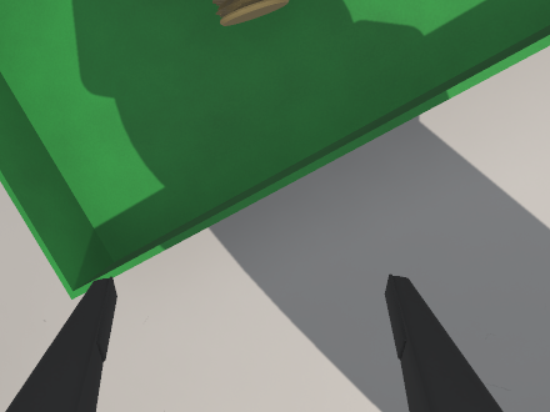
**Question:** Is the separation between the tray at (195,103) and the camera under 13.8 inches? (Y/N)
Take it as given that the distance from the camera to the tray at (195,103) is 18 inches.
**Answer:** N.

